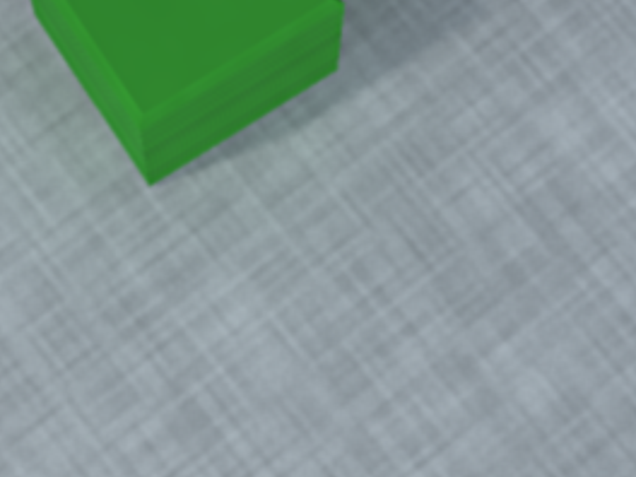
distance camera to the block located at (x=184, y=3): 29.4 centimeters
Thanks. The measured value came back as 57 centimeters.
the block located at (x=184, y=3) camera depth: 57 centimeters
